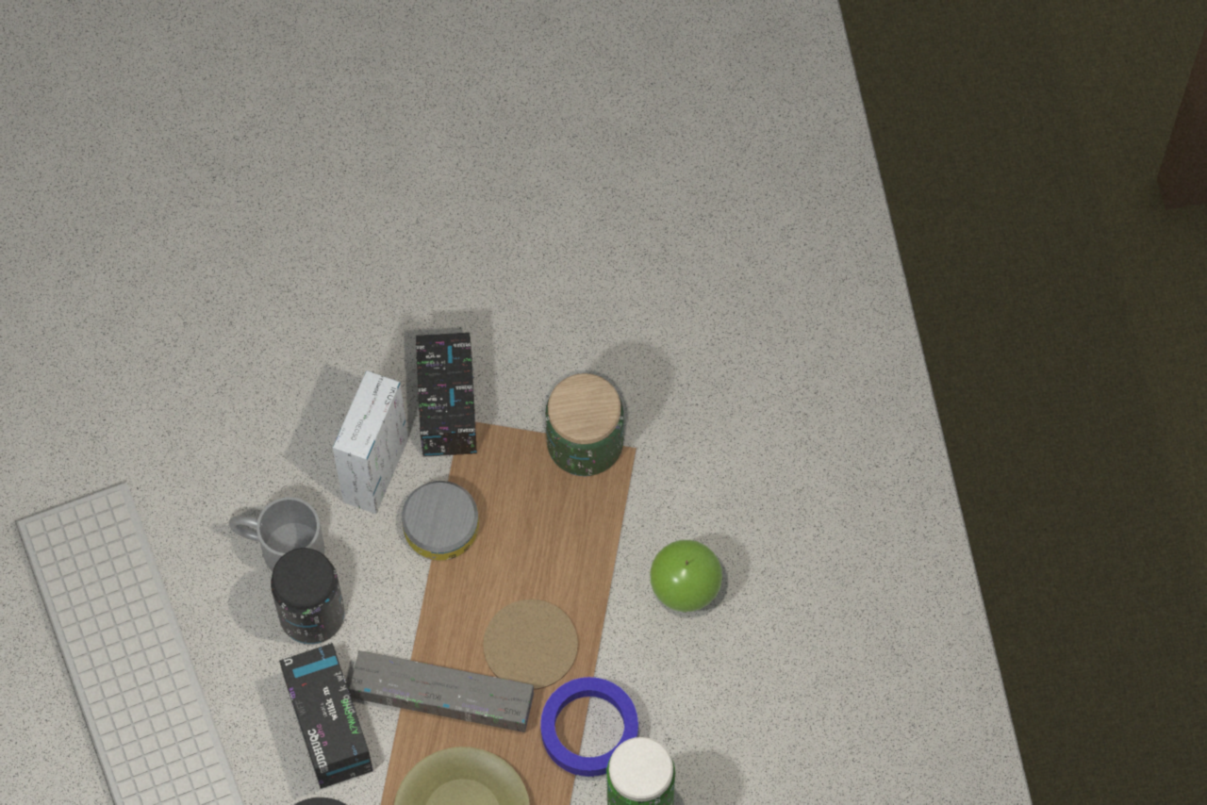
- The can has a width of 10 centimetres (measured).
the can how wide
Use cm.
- 10 centimetres
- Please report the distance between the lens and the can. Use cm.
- about 457 centimetres
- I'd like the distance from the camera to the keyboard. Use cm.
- about 452 centimetres
